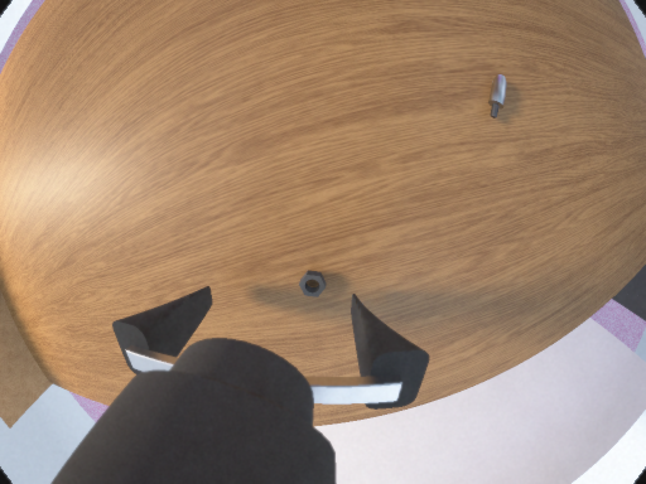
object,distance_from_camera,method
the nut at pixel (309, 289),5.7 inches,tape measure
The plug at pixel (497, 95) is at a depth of 4 inches.
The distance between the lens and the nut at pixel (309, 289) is 5.7 inches.
